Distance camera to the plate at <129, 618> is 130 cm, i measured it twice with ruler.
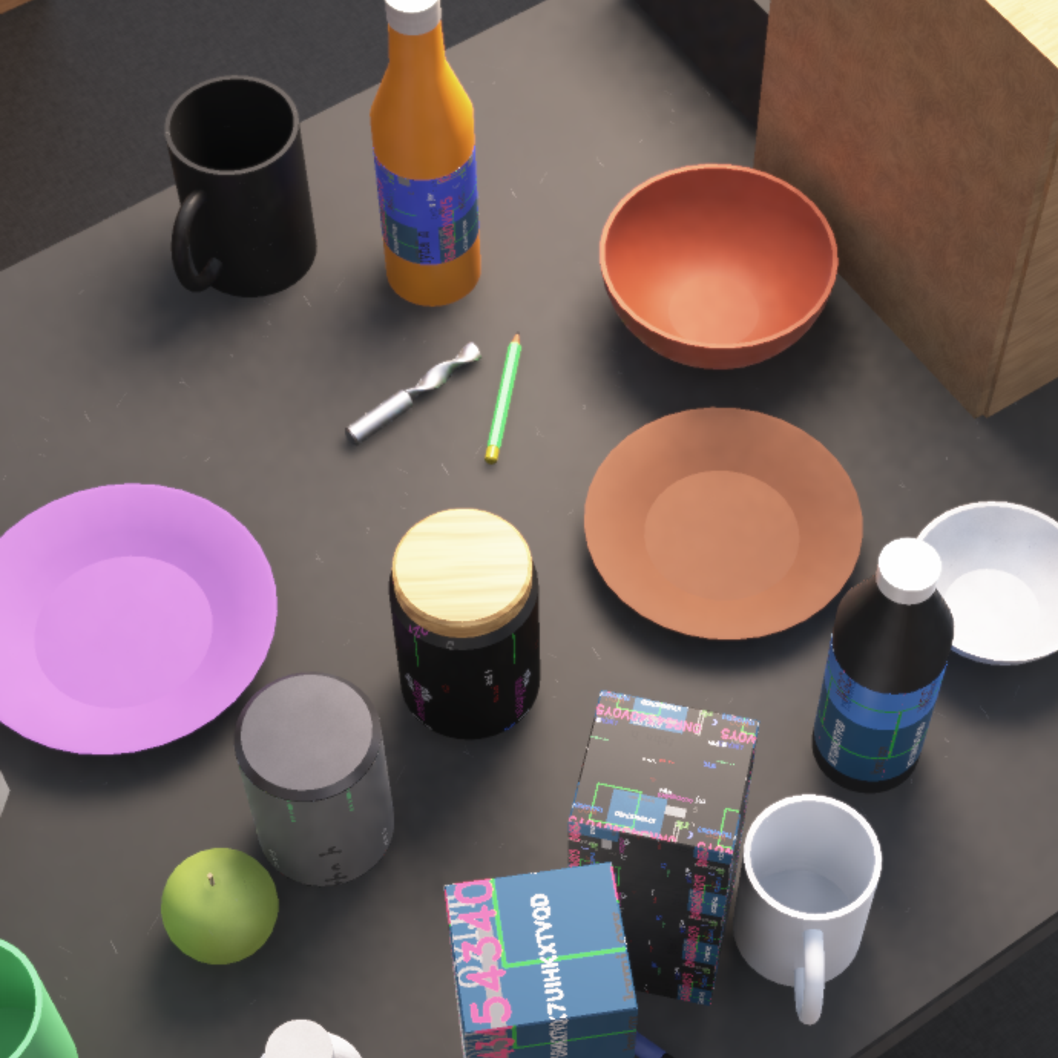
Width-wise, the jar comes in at 7.7 cm.
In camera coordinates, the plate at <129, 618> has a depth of 130 cm.
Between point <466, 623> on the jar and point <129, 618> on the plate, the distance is 24.8 cm.
